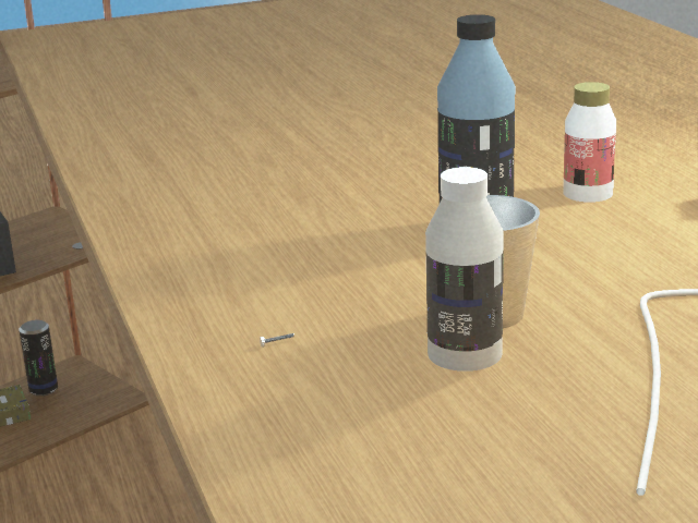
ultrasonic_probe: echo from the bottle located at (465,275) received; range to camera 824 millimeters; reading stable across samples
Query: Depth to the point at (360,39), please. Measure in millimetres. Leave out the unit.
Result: 1673
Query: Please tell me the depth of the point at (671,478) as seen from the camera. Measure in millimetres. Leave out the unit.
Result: 729
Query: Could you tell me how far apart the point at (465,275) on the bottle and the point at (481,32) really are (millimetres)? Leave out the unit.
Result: 249
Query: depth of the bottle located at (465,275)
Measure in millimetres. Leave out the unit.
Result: 824
